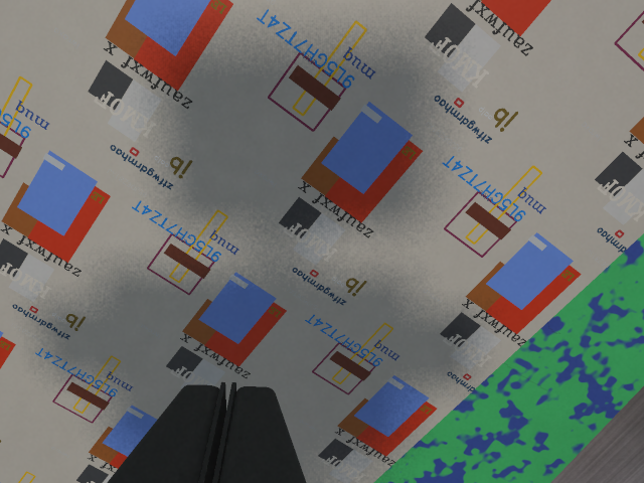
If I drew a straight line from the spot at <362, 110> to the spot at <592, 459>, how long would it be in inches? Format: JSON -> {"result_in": 5.8}
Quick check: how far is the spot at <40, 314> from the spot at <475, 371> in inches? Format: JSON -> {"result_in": 5.4}
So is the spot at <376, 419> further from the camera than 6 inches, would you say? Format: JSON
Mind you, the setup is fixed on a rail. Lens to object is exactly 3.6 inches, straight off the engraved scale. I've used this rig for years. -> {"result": false}
